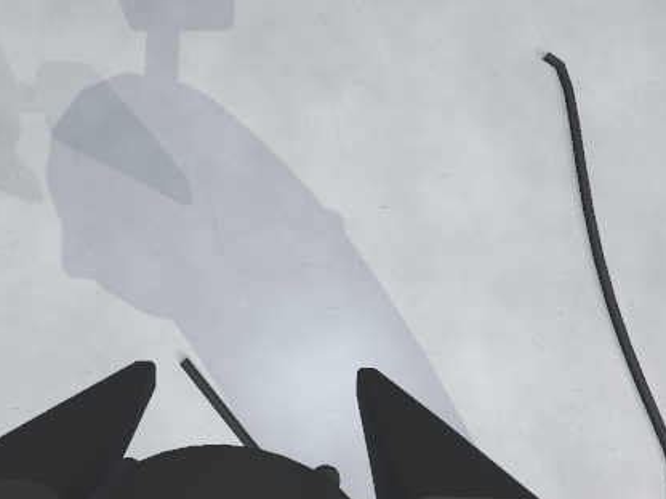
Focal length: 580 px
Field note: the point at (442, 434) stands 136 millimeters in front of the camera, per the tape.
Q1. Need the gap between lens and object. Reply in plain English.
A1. The distance between the lens and the point at (442, 434) is 136 millimeters.

